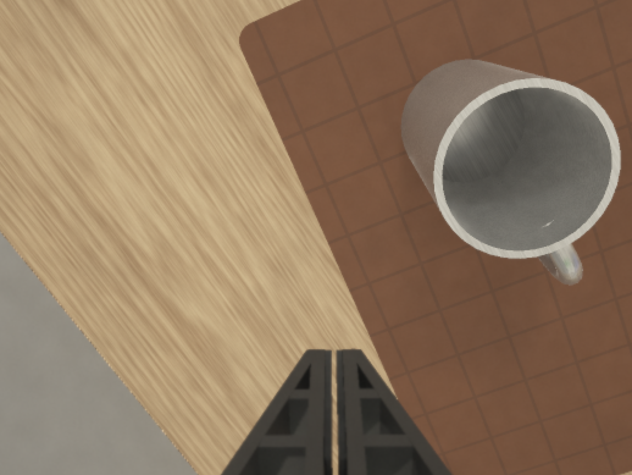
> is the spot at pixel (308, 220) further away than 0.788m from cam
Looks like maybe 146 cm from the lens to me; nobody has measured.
No
